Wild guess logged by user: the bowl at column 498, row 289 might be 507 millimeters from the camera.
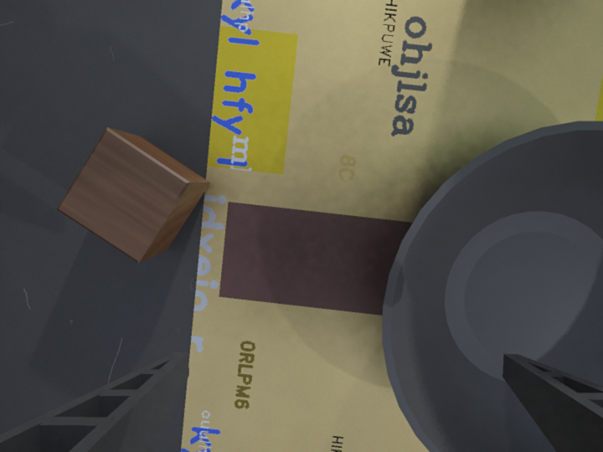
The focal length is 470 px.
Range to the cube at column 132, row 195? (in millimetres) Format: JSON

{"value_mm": 165}

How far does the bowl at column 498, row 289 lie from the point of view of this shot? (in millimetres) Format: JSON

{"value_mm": 197}

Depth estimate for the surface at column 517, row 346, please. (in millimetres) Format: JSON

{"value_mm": 199}

